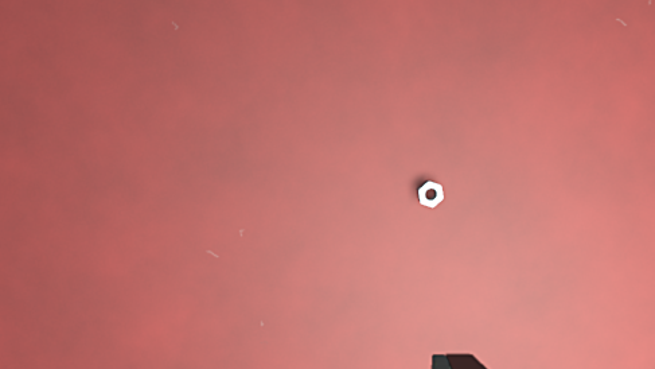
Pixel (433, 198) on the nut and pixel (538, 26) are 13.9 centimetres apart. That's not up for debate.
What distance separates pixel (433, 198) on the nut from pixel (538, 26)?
13.9 centimetres
